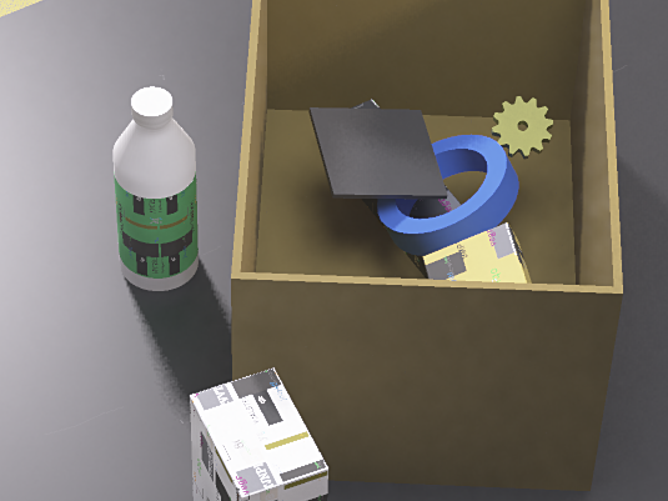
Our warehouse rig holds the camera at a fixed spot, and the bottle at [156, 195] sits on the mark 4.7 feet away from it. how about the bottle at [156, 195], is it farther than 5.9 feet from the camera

No.

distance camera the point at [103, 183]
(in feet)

5.1

